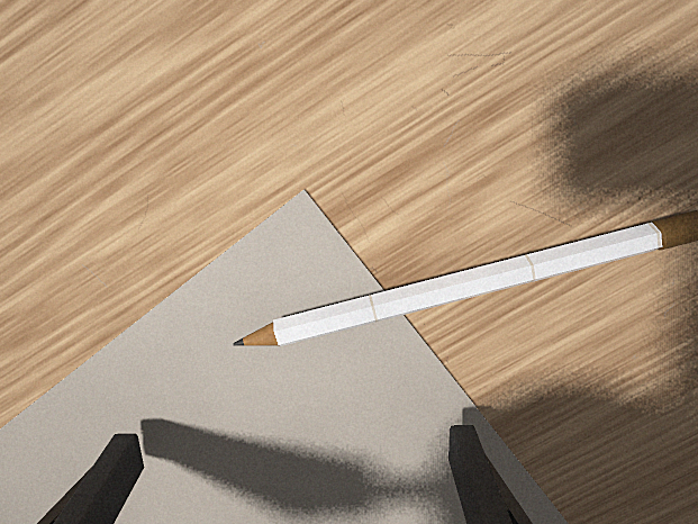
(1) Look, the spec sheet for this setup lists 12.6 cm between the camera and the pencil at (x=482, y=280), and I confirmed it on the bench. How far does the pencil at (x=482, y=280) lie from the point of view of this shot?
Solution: 12.6 cm
